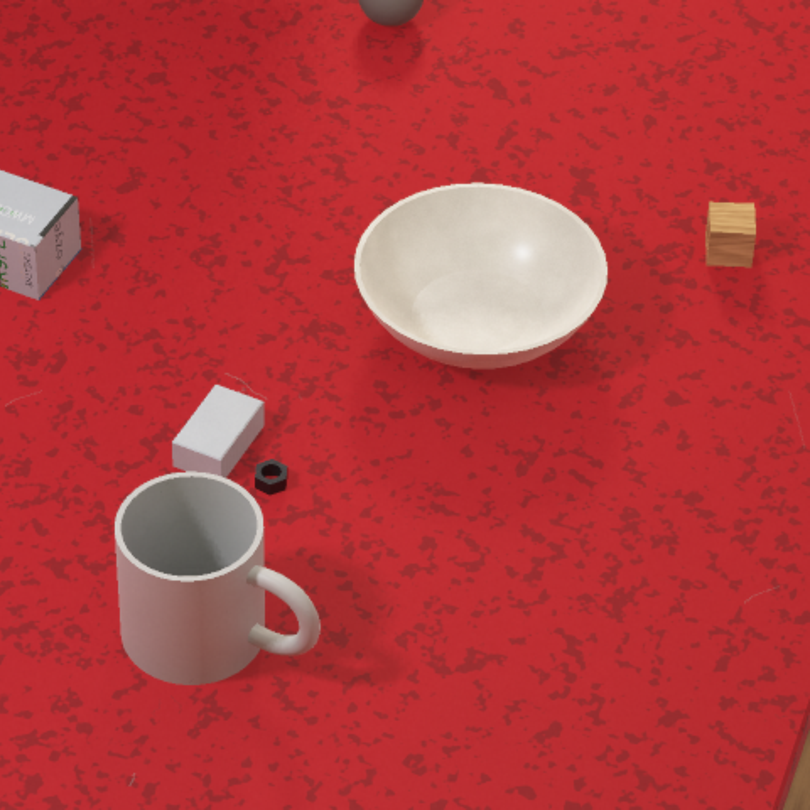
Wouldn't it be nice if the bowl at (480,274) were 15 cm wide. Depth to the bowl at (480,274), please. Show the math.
Real size: about 13.2 cm
Edges: (356, 276), (606, 276)
Apparent size = 606 - 356 = 250 px
Focal length: about 3230 px
Depth = focal length * real size / apparent size = 3230 * 13.2 / 250 = 170.5 cm
